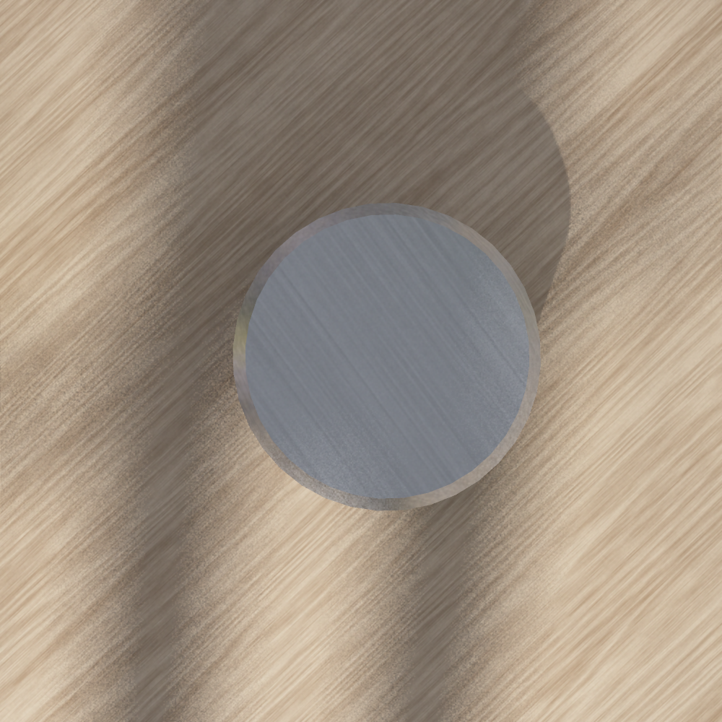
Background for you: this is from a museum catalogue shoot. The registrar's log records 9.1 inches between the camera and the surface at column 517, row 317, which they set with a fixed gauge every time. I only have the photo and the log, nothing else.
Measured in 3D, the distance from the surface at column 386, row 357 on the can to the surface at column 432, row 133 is 3.4 inches.
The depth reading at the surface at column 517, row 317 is 9.1 inches.
